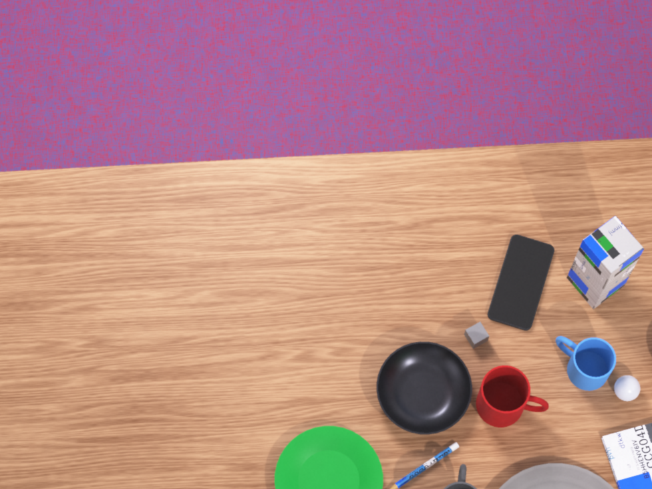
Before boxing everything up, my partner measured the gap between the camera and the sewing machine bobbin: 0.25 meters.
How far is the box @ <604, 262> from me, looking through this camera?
2.75 meters.
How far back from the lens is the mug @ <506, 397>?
2.88 meters.
